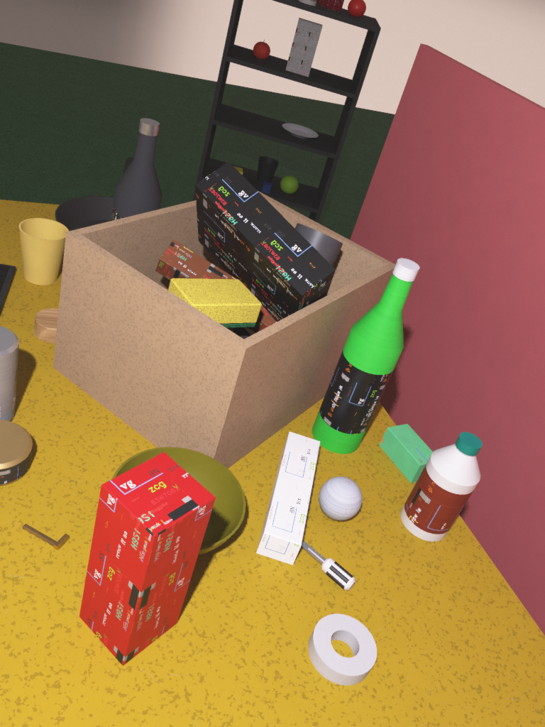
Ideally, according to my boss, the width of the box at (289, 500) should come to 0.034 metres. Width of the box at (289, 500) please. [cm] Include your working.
Distance from the camera ≈ 84.1 cm
Opposite edges: (272, 493), (309, 502)
Size in the image = √((309 - 272)² + (502 - 493)²) = 38 px
Focal length ≈ 670 px
Physical size = distance from the camera × size in the image / focal length = 84.1 × 38 / 670 = 4.8 cm
